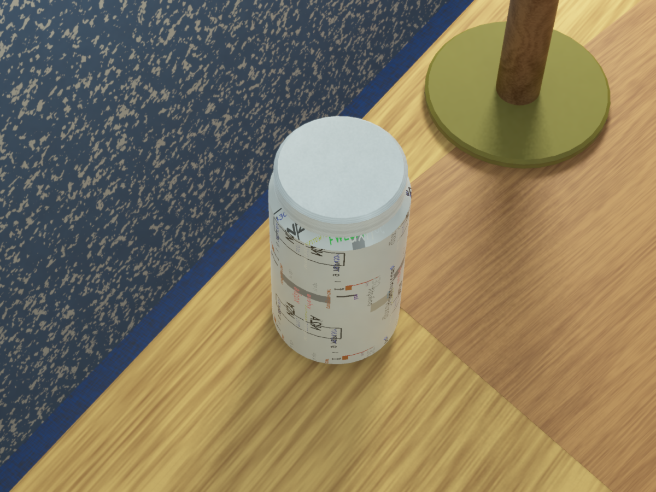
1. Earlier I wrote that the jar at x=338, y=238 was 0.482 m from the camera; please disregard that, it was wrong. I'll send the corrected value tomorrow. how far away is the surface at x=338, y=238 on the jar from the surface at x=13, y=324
Approx. 0.672 m
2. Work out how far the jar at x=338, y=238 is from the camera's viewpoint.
Approx. 0.679 m
